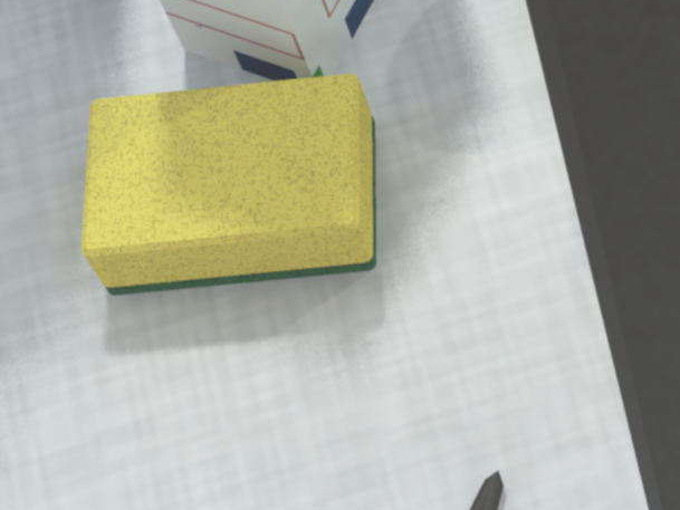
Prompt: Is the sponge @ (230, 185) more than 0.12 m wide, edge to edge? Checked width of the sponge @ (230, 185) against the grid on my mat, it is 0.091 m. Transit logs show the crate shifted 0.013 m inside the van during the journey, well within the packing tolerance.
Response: no

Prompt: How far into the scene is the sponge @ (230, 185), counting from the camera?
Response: about 1.058 m

